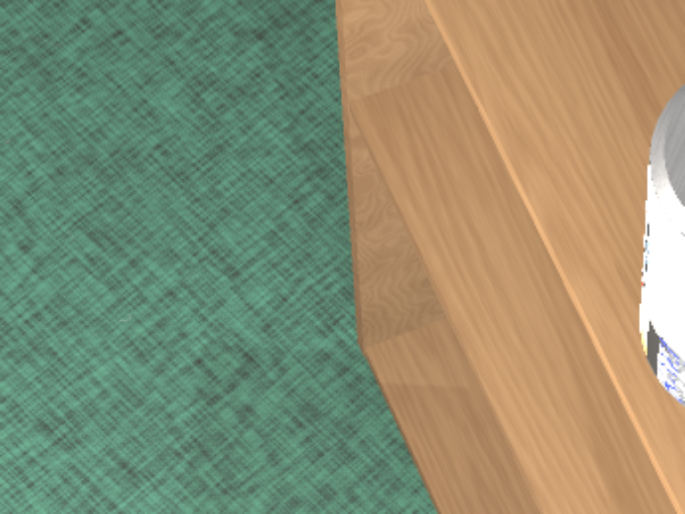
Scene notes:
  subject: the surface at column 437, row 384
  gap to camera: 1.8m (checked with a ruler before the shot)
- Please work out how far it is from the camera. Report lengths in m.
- 1.8m
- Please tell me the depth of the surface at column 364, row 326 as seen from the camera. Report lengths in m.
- around 1.79m
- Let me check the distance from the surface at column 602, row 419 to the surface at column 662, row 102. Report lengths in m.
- around 0.2m
